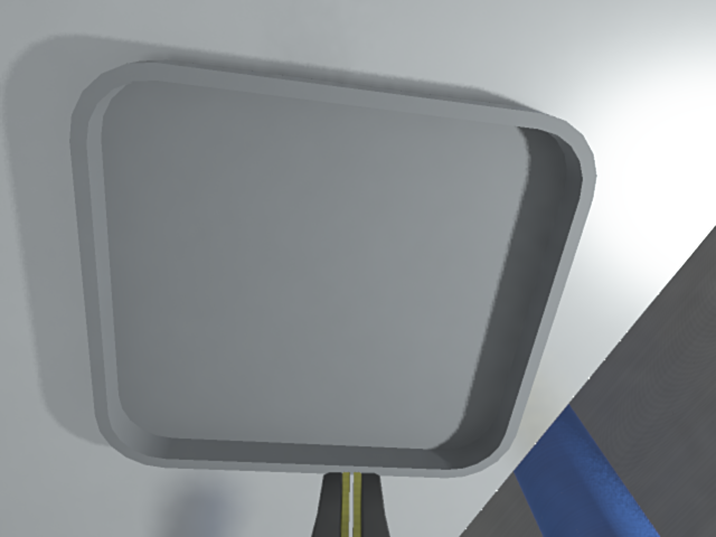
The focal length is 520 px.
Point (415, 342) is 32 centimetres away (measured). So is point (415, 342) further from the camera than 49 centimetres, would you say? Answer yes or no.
no
